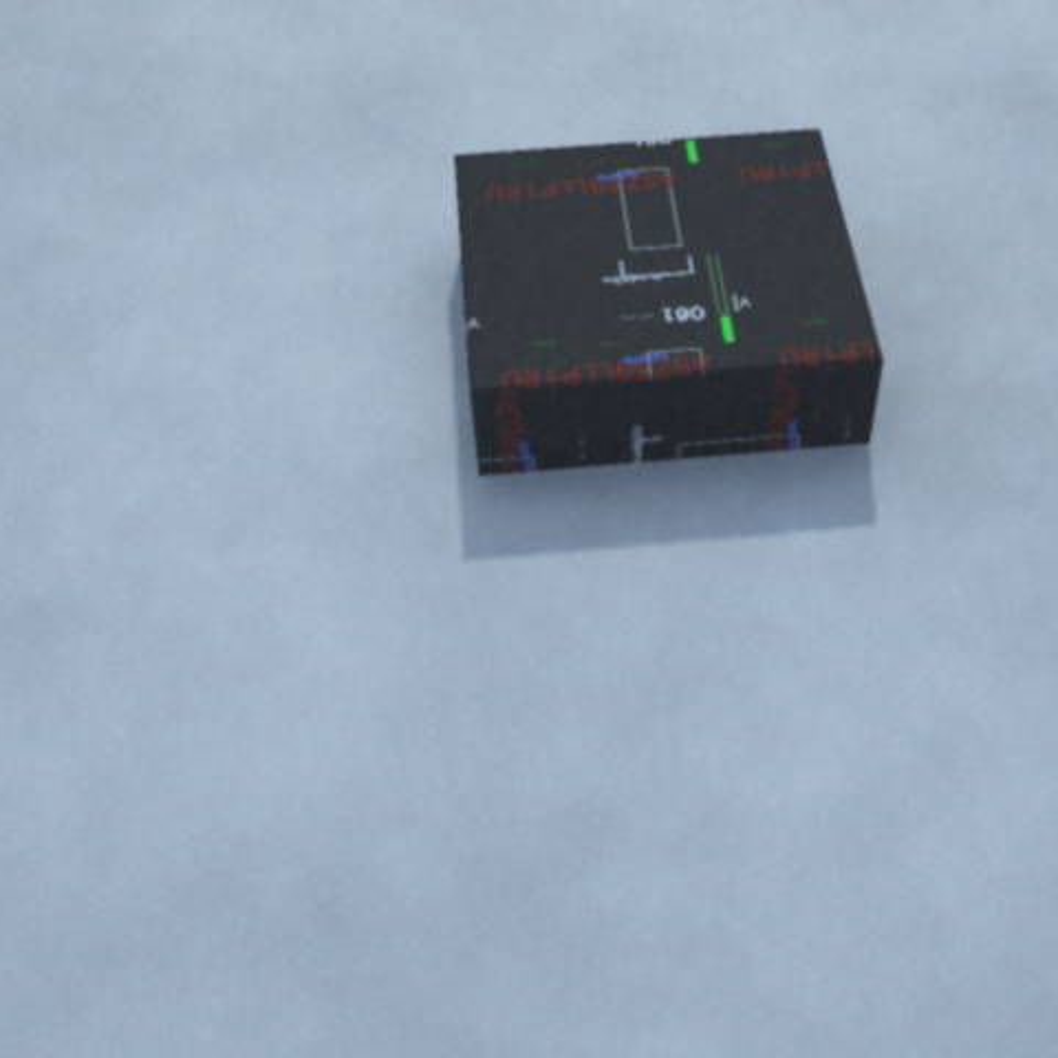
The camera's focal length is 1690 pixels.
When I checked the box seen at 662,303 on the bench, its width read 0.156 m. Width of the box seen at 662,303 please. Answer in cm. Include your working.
Physical size = 15.6 cm, as given
No estimate is needed, so the answer is 15.6 cm.
